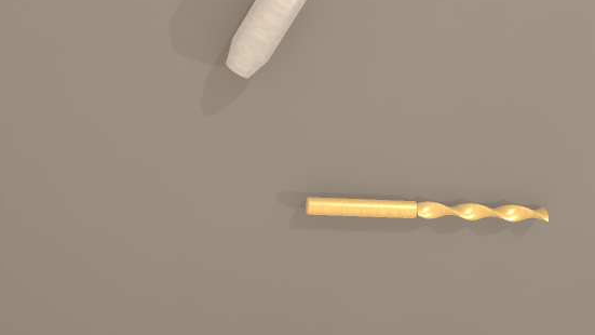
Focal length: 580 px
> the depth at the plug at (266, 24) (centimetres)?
Looks like 15 centimetres.
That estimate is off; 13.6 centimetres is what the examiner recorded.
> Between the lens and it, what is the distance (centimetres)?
The camera is 13.6 centimetres from the plug at (266, 24).
